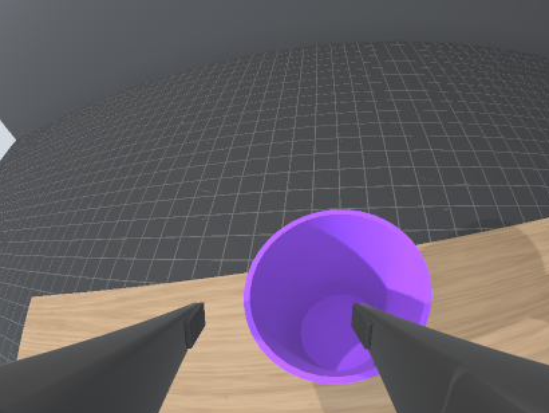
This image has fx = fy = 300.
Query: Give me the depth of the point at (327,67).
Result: 16.9 inches.
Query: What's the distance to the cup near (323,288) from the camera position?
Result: 7.6 inches.
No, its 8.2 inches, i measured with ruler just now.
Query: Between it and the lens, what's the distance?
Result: 8.2 inches.
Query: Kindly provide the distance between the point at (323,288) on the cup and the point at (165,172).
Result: 10.5 inches.
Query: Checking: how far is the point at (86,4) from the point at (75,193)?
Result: 17.9 inches.
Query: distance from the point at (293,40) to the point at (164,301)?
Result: 21.2 inches.
